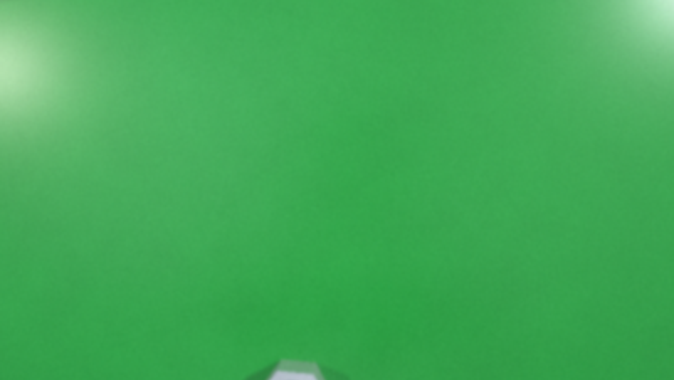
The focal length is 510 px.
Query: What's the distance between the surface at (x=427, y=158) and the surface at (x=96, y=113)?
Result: ~10.8 centimeters
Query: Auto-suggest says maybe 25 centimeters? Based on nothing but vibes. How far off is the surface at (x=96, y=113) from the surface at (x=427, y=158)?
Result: ~10.8 centimeters
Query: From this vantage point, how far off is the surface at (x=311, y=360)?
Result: ~15.8 centimeters
